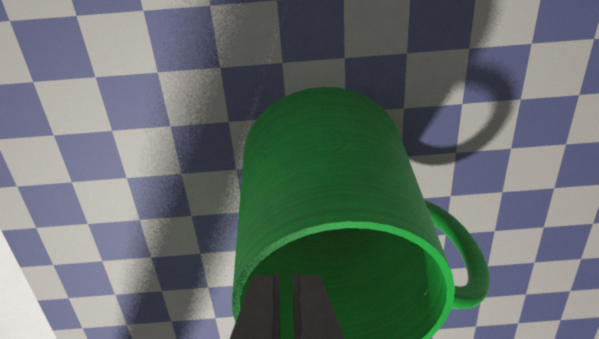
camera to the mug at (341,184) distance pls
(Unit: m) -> 0.2 metres
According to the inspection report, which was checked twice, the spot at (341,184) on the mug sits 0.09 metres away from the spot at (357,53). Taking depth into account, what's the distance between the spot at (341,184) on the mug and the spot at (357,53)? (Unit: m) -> 0.09 metres
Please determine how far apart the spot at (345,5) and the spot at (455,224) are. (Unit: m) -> 0.13 metres
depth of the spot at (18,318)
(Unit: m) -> 0.37 metres
